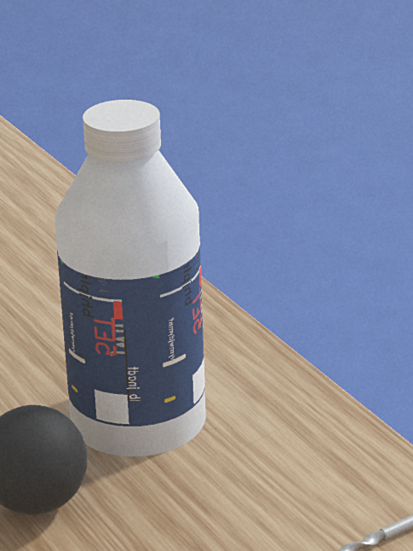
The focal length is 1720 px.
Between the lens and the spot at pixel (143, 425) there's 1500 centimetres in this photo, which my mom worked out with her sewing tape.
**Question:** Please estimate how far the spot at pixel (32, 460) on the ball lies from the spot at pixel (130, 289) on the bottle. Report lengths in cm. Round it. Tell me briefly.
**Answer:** 8 centimetres

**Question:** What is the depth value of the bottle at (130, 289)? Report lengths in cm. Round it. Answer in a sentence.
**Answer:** The camera is 68 centimetres from the bottle at (130, 289).

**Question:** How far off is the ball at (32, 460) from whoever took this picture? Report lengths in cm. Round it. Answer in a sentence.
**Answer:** Its depth is about 66 centimetres.

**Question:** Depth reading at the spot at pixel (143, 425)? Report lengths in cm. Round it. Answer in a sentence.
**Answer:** About 71 centimetres, going by the photo. Is 1500 centimetres a typo?

